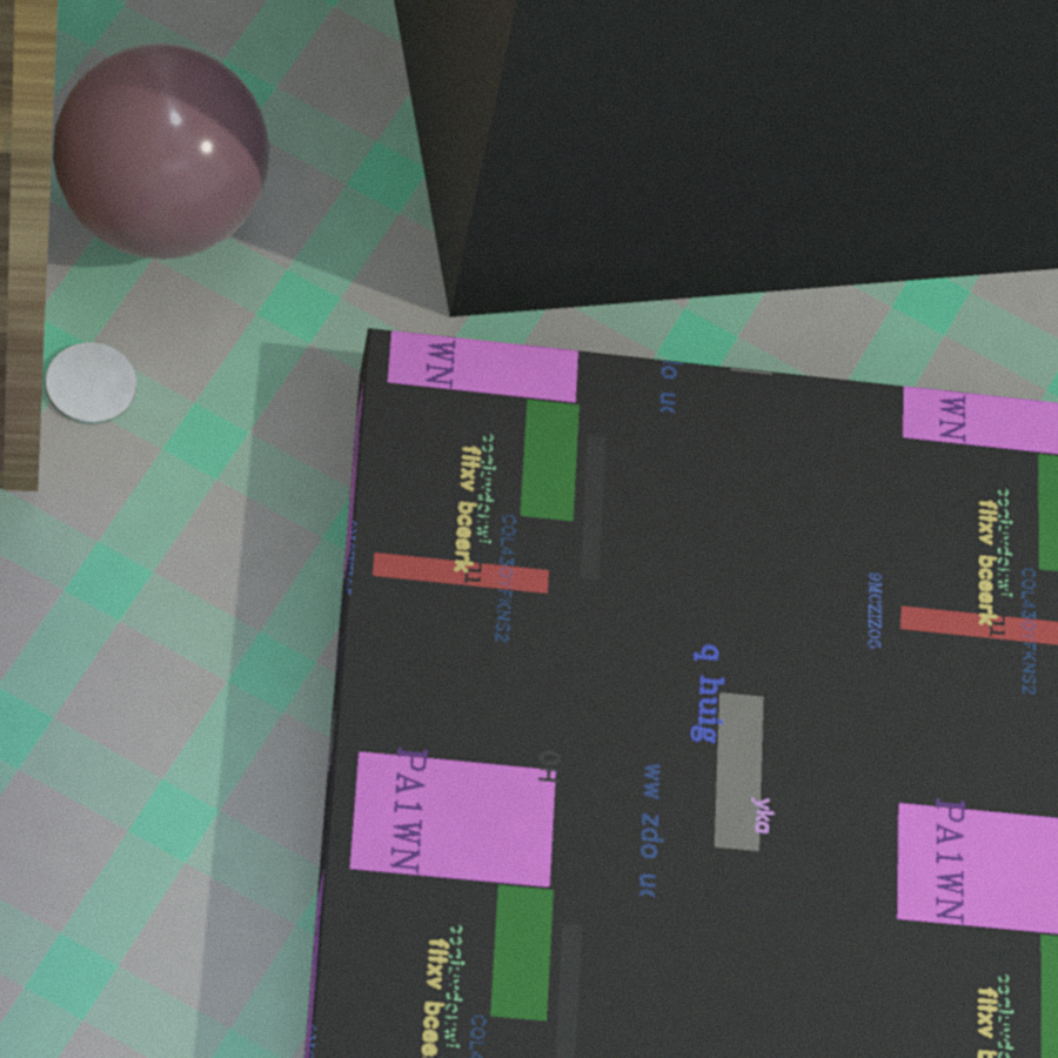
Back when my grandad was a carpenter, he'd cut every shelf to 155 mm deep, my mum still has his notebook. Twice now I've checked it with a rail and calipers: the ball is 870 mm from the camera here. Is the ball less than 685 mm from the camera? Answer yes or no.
no

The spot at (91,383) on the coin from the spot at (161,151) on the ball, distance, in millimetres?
55 mm

